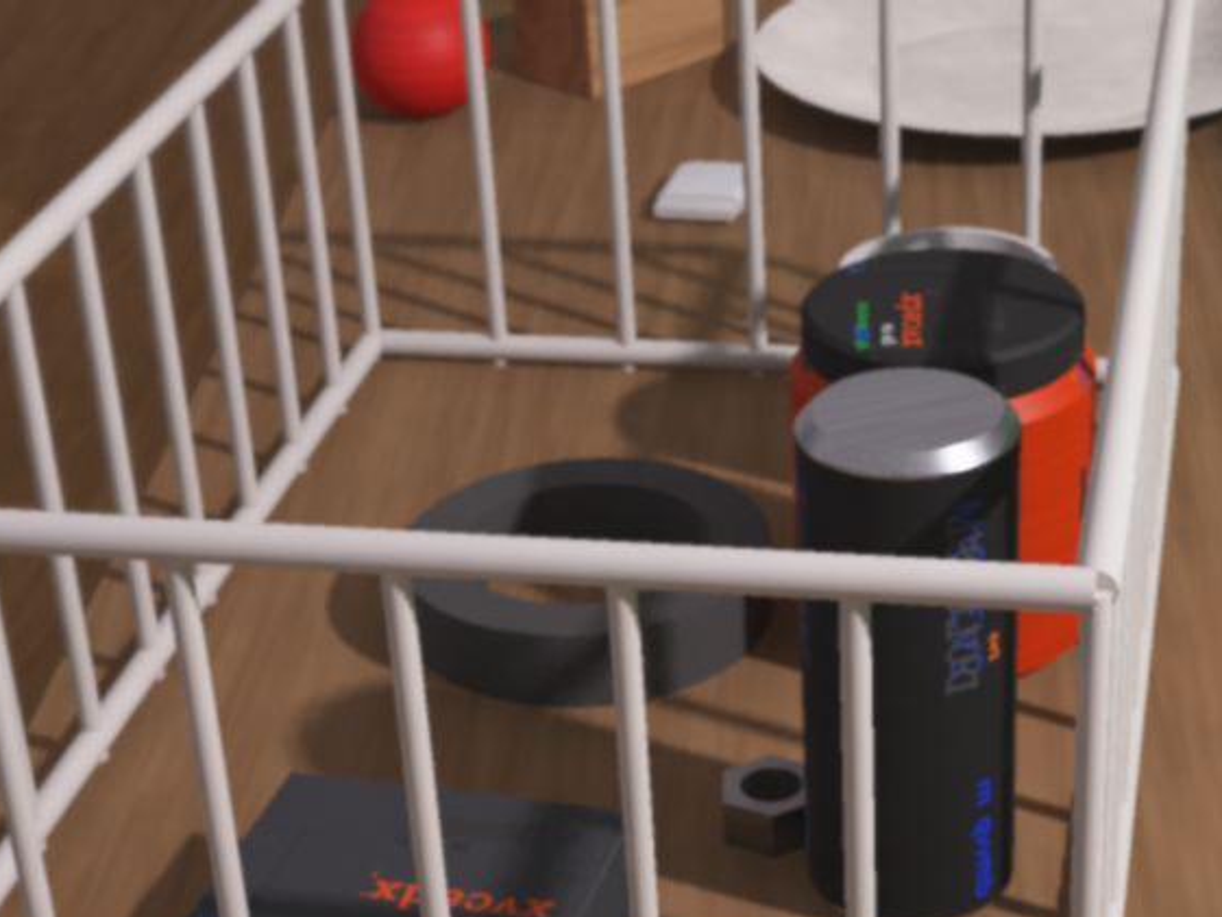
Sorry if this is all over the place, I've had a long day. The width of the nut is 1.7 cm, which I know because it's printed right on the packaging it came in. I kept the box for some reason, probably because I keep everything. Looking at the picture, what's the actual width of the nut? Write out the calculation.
Physical size = 1.7 cm (from the question)
Answer: 1.7 cm
